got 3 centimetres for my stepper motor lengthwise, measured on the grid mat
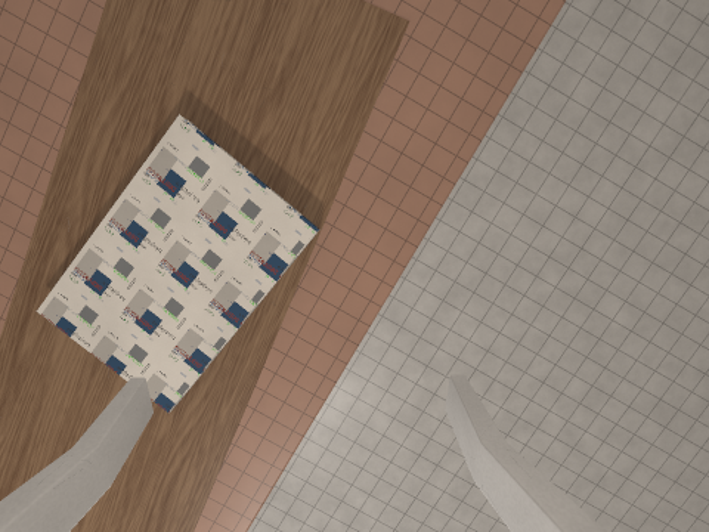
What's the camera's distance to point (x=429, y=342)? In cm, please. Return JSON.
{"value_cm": 95.3}
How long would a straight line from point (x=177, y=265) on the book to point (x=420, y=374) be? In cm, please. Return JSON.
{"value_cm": 79.4}
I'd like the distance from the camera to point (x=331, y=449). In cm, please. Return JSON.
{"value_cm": 98.4}
